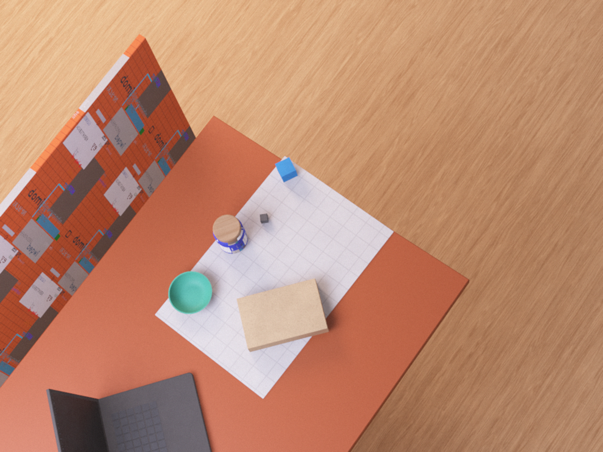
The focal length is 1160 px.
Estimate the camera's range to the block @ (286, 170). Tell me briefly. Roughly 9.4 ft.
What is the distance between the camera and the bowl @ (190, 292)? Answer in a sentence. The camera is 9.3 ft from the bowl @ (190, 292).
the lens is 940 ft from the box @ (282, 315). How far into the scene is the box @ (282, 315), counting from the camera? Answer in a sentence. 940 ft can't be right. It looks like about 9 ft.
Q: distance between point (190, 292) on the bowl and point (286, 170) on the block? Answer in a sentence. That's roughly 1.3 ft.
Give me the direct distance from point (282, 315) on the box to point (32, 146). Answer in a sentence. That's roughly 4.9 ft.
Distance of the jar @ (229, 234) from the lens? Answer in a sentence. It's roughly 9.1 ft from the lens.
